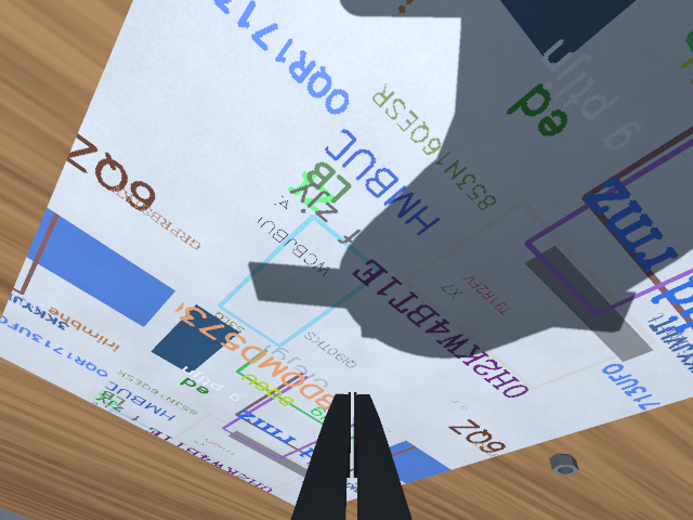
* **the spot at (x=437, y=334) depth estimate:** 6 in
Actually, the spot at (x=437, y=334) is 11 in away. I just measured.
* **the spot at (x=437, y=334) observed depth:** 11 in
